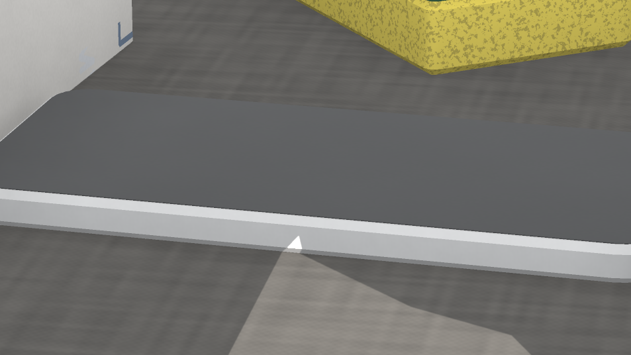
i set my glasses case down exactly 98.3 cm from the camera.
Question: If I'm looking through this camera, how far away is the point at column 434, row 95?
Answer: Around 64.1 cm.

